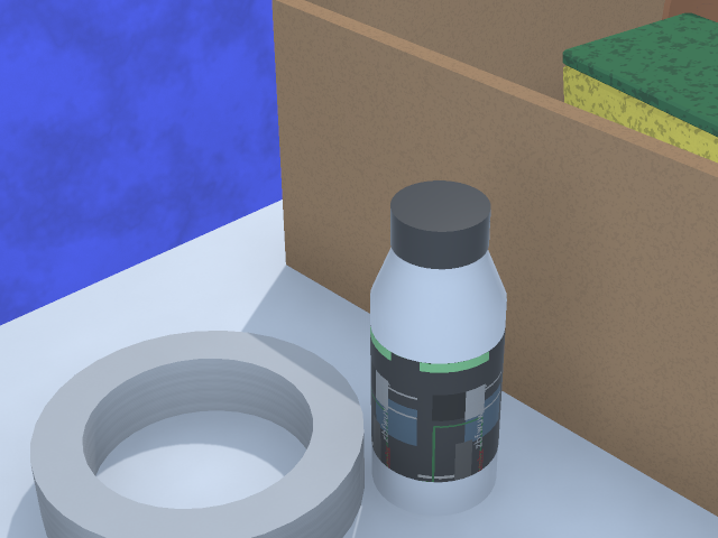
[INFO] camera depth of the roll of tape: 47.1 centimetres
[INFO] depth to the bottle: 39.4 centimetres
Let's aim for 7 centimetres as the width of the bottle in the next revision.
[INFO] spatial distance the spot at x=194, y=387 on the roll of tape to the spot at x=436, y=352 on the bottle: 11.4 centimetres
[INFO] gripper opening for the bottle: 4.2 centimetres
